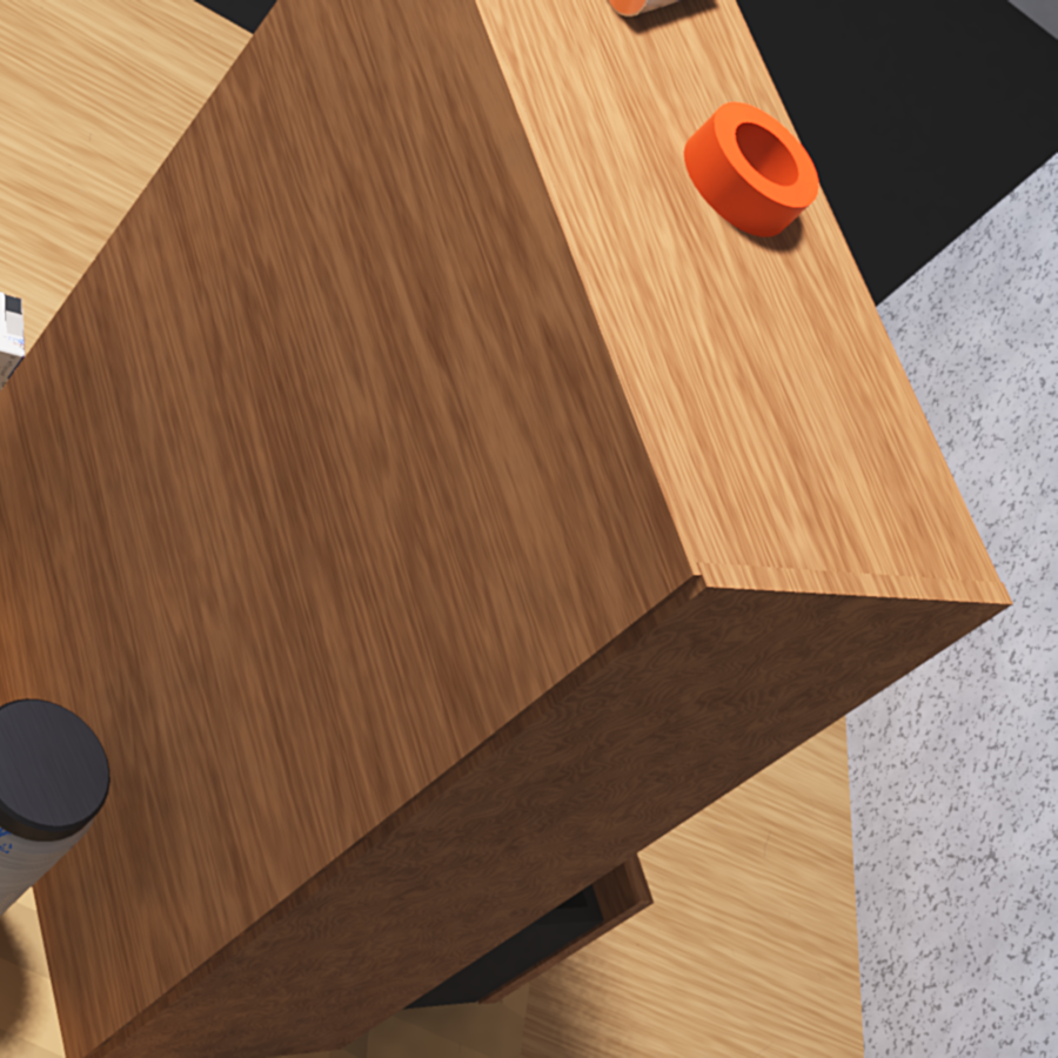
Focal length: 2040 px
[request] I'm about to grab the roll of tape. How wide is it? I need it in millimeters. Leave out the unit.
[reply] 51
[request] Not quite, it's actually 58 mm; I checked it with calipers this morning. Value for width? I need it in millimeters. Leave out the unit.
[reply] 58
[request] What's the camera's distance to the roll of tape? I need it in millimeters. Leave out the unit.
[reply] 903
